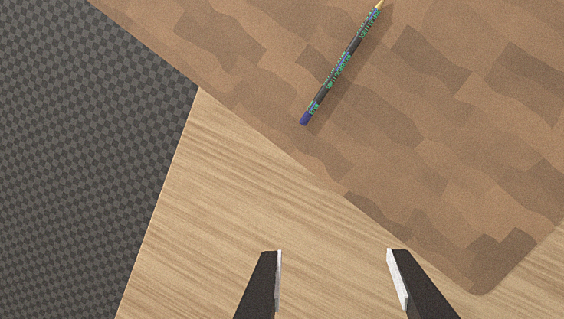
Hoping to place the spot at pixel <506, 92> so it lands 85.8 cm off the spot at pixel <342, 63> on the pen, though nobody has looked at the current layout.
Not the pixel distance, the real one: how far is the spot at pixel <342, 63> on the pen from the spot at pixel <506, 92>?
15.1 cm
